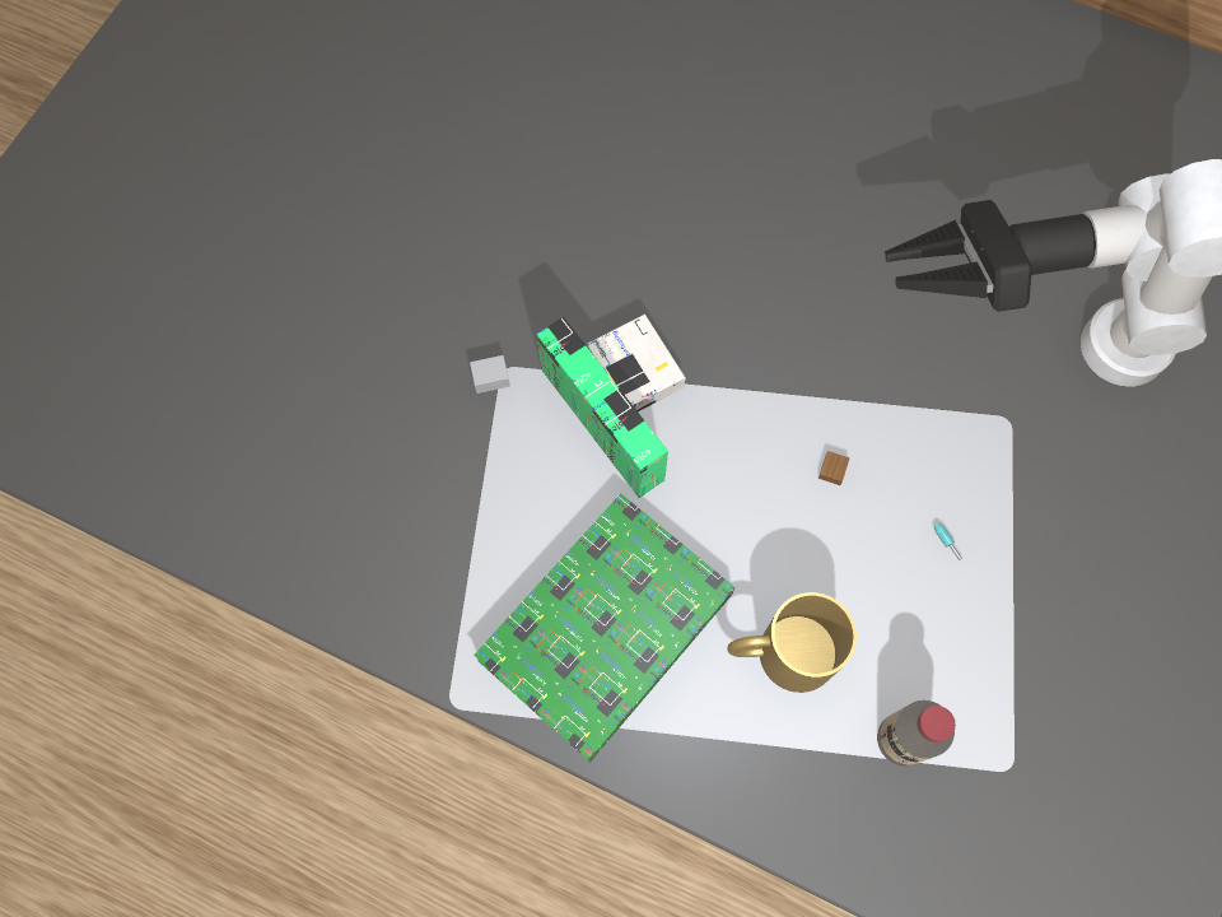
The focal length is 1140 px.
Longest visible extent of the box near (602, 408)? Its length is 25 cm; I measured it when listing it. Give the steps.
Physical size: about 25.0 cm, as given
No estimate is needed, so the answer is 25.0 cm.
